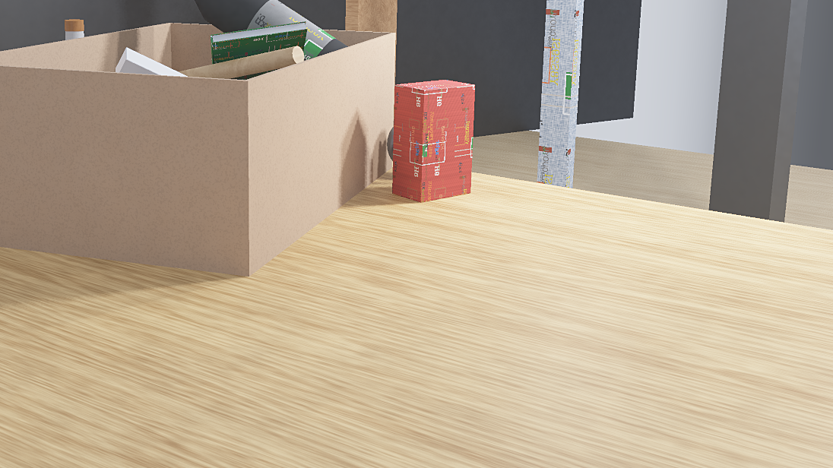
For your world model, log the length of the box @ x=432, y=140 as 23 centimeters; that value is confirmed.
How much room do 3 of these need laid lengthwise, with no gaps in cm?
69
